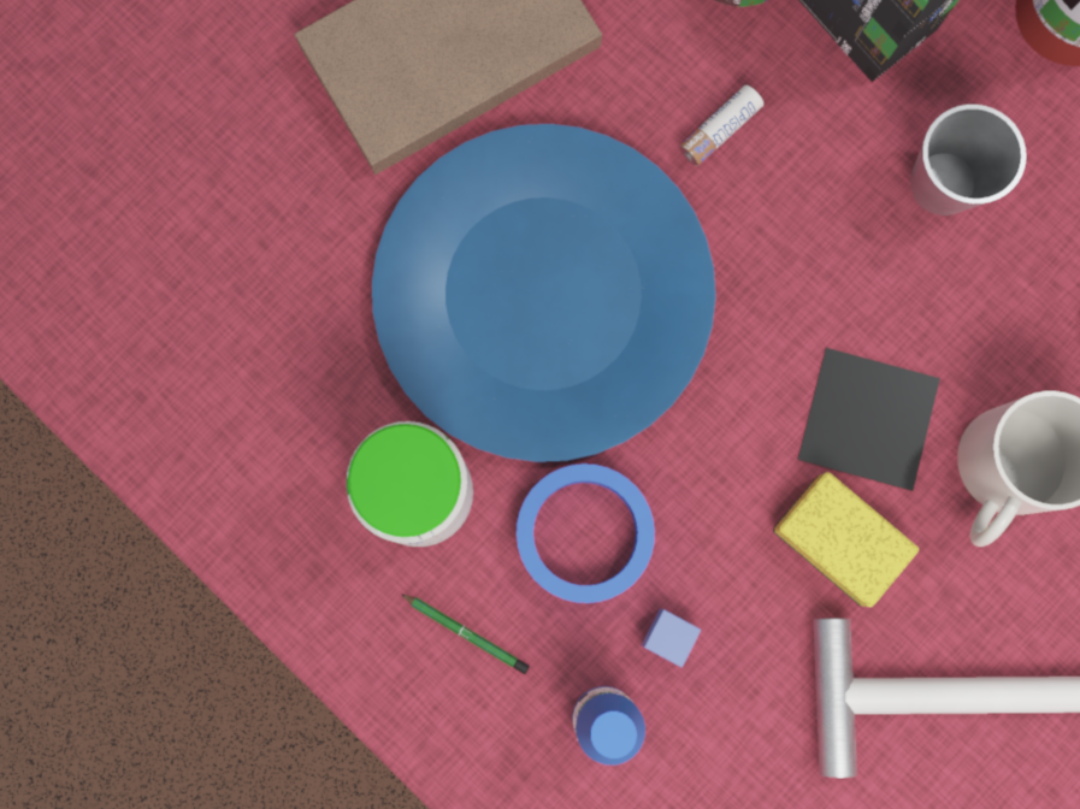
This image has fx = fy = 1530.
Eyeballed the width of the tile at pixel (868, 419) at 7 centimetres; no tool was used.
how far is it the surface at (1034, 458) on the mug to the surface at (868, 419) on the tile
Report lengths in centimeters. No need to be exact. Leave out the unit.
12
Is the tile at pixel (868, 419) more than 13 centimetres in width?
No.
